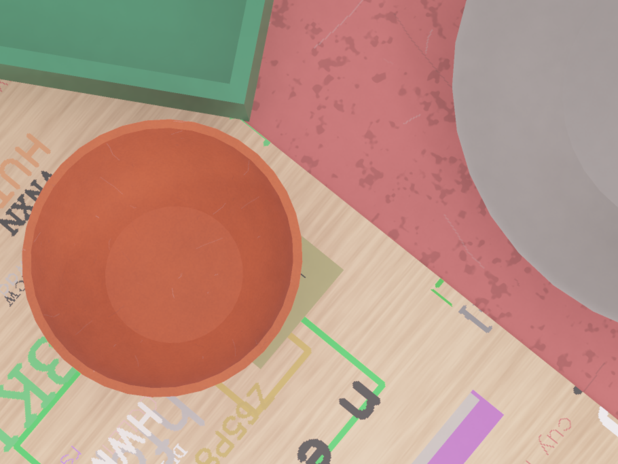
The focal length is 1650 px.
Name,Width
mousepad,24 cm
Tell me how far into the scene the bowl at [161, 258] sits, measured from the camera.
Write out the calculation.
True size ≈ 9.2 cm
Edges: (22, 258), (301, 258)
Size in pixels = 301 − 22 = 279 px
Distance from the camera = focal length × true size ÷ size in pixels = 1650 × 9.2 ÷ 279 = 54.4 cm
